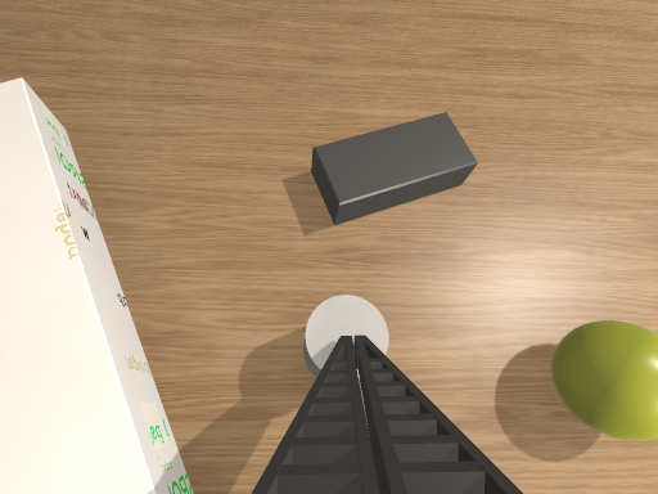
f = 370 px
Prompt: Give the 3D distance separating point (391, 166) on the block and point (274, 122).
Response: 10 cm

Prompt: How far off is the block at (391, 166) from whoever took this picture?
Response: 23 cm

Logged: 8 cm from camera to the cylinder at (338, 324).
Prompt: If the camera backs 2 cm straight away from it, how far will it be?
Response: 10 cm

